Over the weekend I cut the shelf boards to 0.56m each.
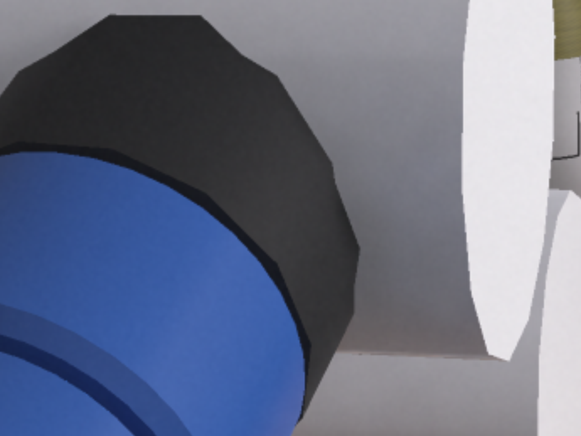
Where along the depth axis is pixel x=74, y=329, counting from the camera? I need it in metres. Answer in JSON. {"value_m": 0.37}
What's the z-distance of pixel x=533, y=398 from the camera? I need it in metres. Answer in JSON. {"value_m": 0.64}
